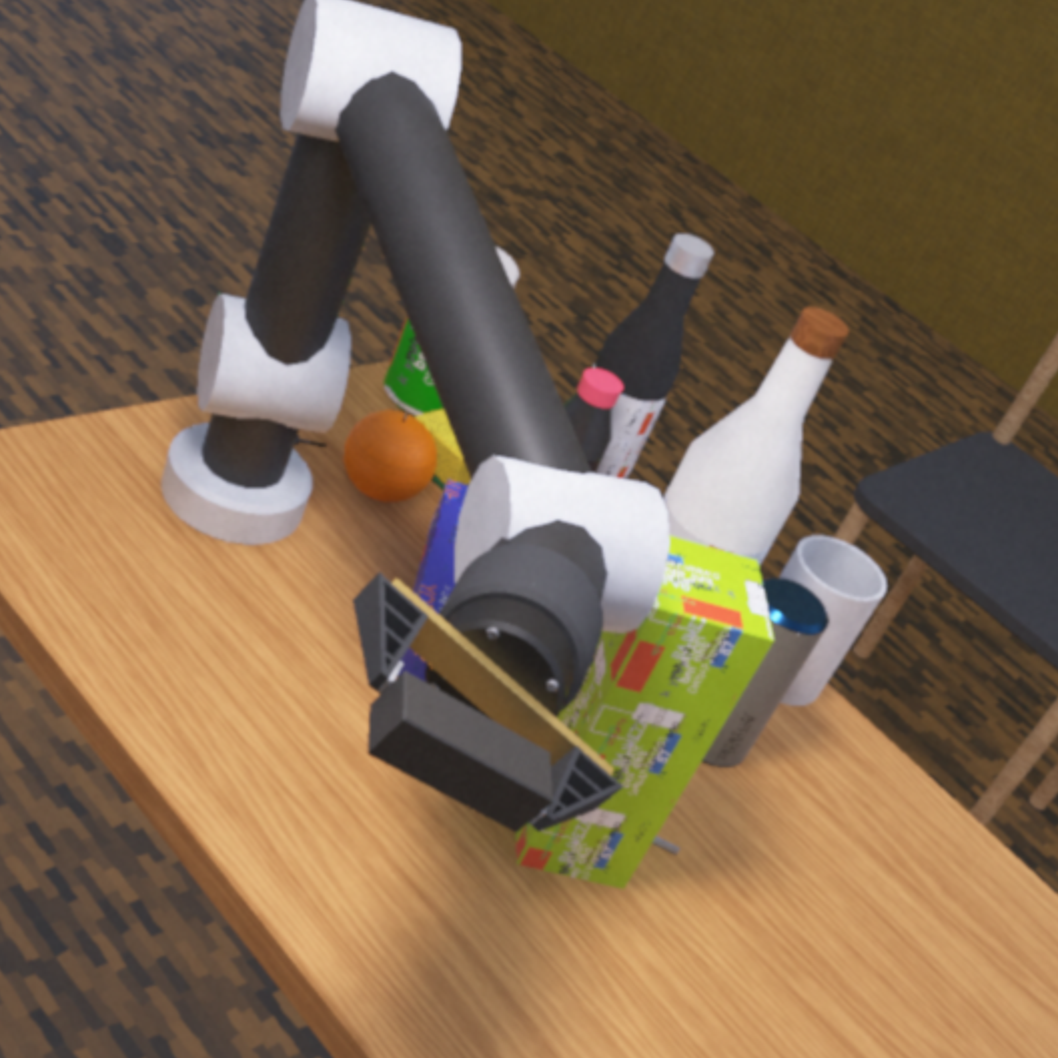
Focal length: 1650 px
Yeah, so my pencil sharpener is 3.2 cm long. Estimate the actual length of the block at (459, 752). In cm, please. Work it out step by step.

Depth ≈ 65.6 cm
Endpoints: (371, 703), (549, 803)
Span in the image = √((549 − 371)² + (803 − 703)²) = 204 px
Physical span = depth × span in the image / focal length = 65.6 × 204 / 1650 = 8.1 cm
